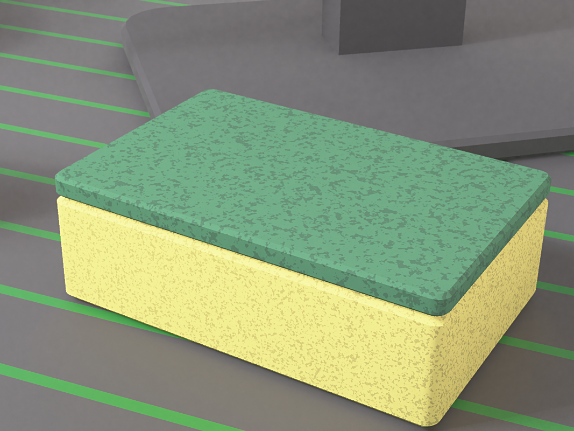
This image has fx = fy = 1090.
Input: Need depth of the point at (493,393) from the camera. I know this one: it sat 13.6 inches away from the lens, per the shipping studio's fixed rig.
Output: 13.6 inches
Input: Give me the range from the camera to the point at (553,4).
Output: approximately 25.9 inches
